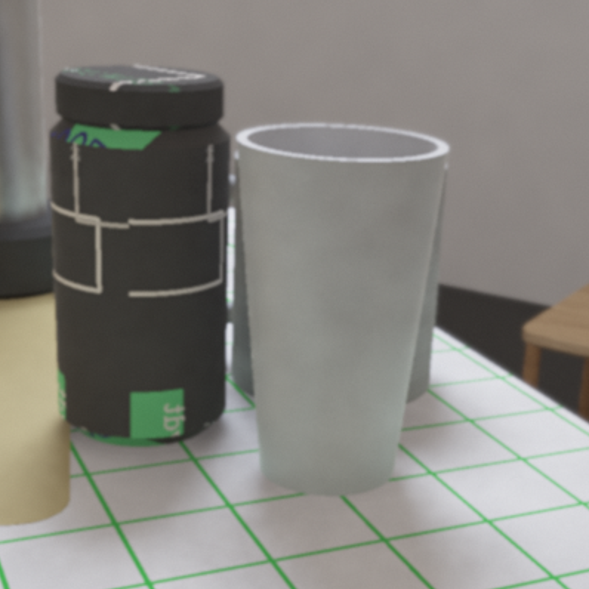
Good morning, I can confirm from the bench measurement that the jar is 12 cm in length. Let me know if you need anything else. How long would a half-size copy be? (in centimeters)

6

